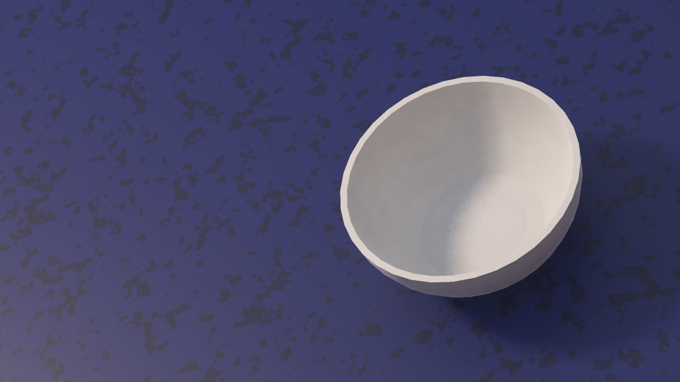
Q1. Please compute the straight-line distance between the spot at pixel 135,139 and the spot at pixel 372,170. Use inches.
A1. About 5.8 in

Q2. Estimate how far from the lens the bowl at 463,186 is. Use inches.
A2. About 38.2 in

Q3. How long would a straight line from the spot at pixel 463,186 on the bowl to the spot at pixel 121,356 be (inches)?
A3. About 6.7 in

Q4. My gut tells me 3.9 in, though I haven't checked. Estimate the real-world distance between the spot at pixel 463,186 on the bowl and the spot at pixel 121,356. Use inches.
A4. About 6.7 in

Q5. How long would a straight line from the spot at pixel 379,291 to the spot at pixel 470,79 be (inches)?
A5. About 4 in

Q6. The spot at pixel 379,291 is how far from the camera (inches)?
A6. About 37.7 in

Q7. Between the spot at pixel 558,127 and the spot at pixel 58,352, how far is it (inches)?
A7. About 9.8 in

